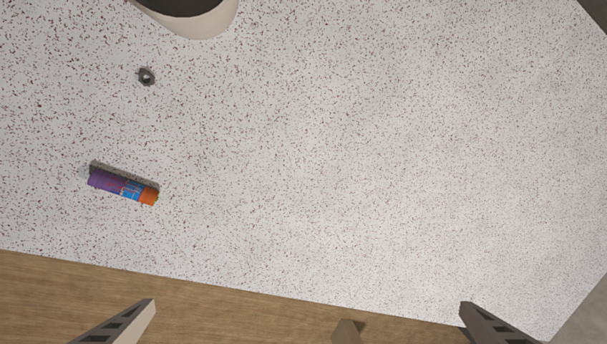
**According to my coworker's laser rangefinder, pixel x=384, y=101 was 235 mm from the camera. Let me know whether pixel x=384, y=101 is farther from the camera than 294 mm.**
No

